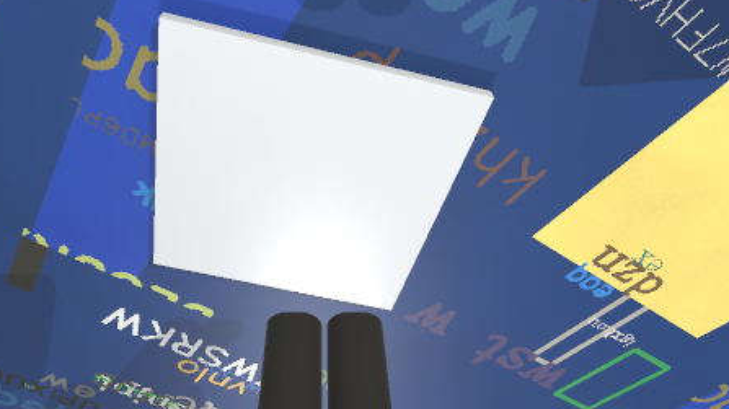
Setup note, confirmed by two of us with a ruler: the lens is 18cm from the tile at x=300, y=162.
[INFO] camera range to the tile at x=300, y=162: 18cm
